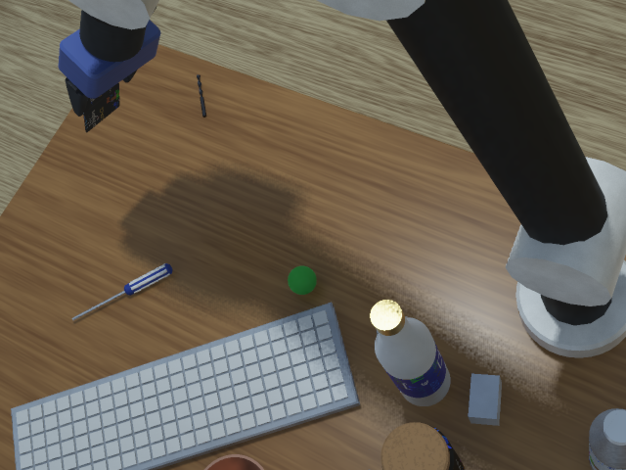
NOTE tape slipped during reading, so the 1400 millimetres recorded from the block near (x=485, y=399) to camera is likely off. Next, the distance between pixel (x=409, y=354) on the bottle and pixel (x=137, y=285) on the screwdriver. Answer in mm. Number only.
435
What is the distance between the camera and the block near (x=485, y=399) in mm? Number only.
1001
